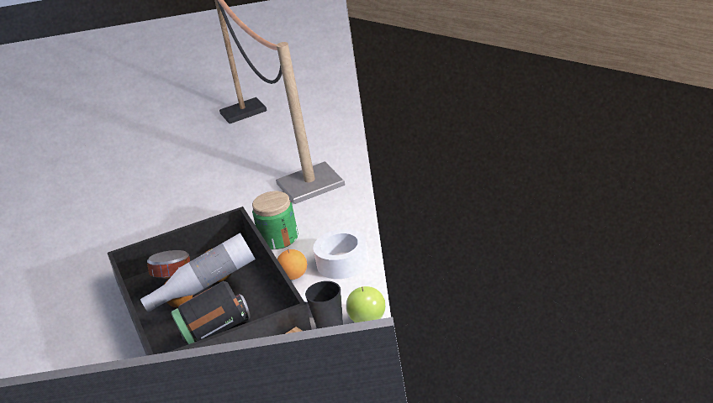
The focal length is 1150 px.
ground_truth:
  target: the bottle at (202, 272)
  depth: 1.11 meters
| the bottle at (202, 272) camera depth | 1.11 meters |
